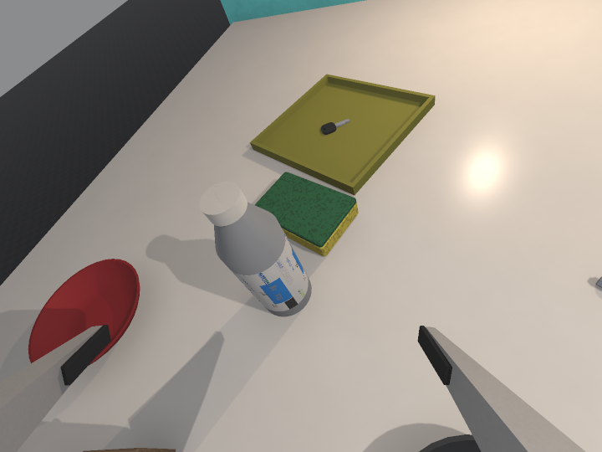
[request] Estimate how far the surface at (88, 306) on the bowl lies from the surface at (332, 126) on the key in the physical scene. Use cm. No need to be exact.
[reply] 41
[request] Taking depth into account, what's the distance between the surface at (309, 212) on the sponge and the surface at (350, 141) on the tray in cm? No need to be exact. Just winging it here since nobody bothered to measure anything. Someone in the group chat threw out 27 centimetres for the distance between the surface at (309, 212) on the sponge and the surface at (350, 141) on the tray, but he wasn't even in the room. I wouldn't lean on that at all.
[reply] 15
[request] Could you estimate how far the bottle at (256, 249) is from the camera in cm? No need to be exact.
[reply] 23
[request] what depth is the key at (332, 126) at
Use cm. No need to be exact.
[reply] 47
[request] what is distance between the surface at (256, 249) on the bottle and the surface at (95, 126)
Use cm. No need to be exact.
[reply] 258
